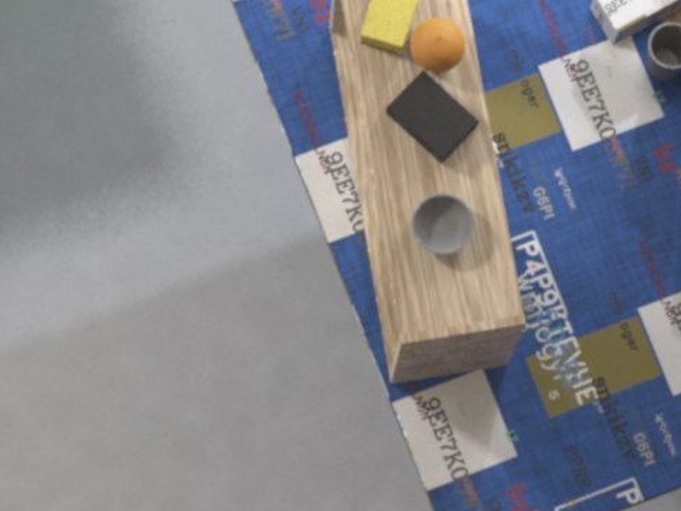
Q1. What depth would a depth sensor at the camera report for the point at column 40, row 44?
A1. Depth: 5.86 m.

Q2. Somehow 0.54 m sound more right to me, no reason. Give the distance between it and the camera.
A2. About 5.86 m from the camera.

